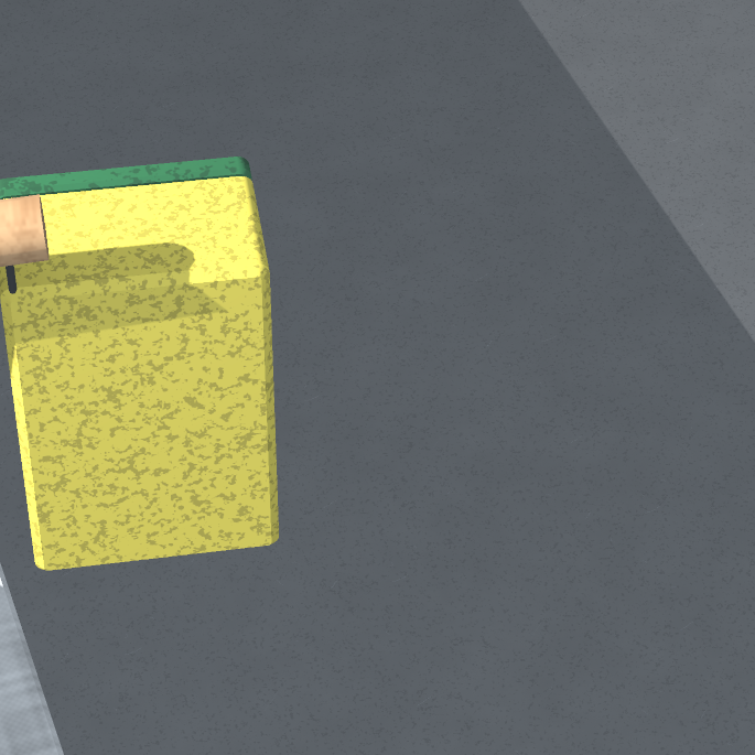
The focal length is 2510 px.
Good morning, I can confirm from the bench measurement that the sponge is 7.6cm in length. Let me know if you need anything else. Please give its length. 7.6cm
